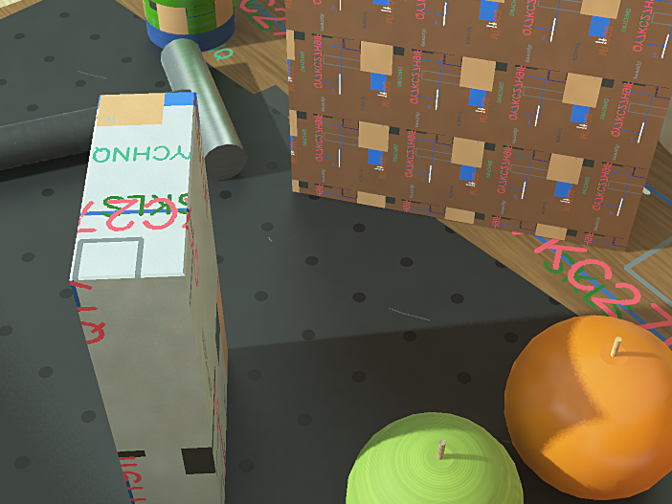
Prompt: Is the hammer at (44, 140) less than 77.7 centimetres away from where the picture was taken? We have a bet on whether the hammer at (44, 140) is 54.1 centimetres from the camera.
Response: yes

